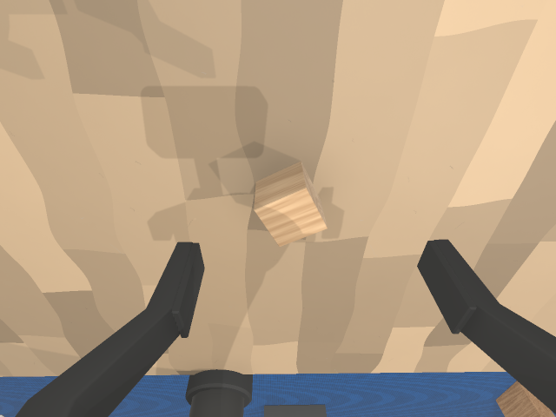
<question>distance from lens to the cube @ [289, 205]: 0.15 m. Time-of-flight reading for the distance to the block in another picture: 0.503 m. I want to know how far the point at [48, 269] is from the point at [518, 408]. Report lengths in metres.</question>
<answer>2.166 m</answer>
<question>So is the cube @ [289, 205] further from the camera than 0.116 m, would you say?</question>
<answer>yes</answer>
